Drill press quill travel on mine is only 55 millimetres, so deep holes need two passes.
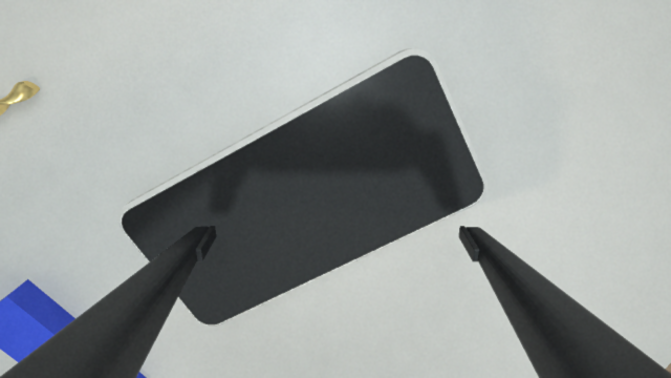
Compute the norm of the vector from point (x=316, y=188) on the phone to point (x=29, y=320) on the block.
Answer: 140 millimetres
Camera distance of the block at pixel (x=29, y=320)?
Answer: 183 millimetres
